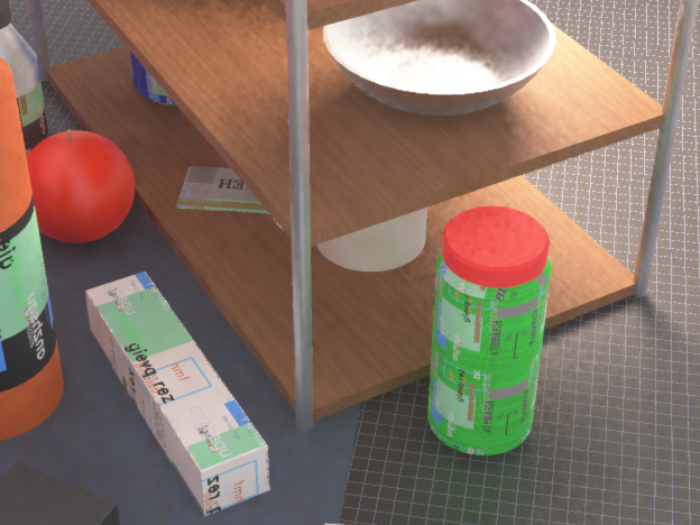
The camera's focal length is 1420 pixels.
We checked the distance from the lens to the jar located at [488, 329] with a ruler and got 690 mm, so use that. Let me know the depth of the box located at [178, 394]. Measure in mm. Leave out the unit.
736
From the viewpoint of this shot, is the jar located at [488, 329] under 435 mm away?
Nope
